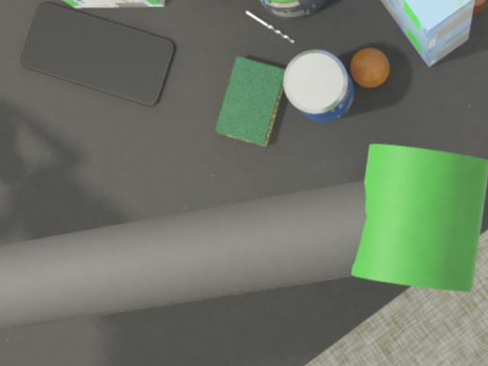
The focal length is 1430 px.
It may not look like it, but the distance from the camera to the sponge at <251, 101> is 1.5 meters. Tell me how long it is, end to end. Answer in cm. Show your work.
Distance = 150.0 cm (given)
Edge pixels: (240, 138), (262, 62)
Size in pixels = √((262 - 240)² + (138 - 62)²) = 79 px
Actual size = distance × size in pixels / focal length = 150.0 × 79 / 1430 = 8.3 cm
